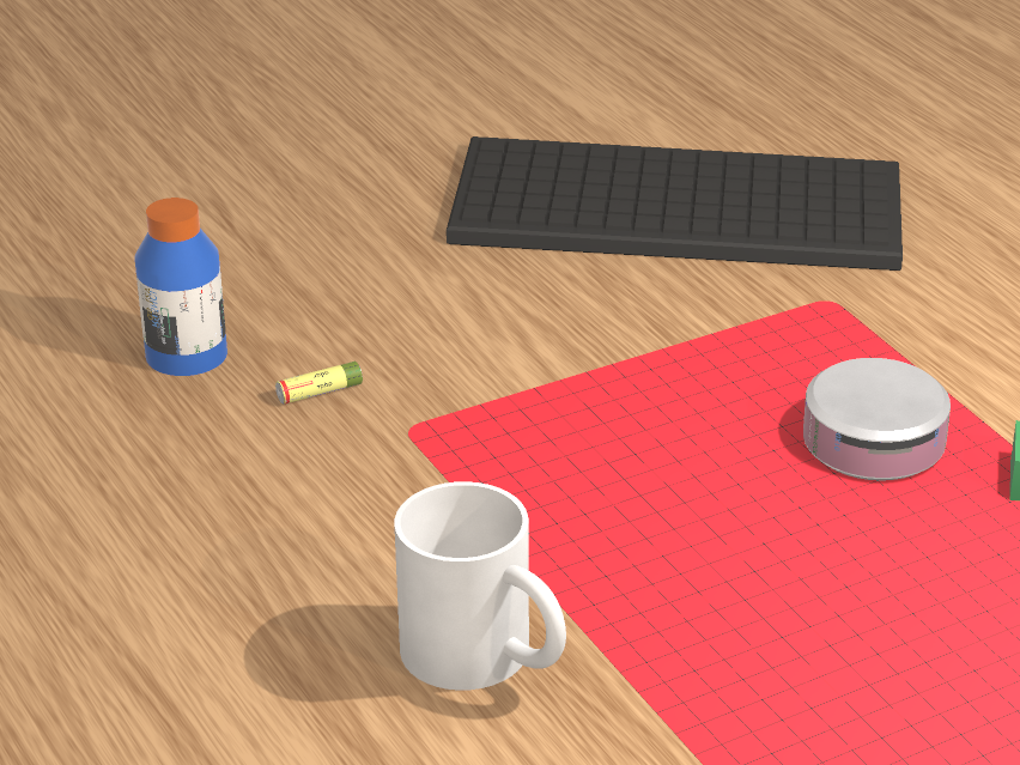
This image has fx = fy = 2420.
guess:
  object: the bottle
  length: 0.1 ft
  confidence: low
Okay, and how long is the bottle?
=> approx. 0.4 ft
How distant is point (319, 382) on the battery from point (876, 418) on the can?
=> approx. 1.1 ft
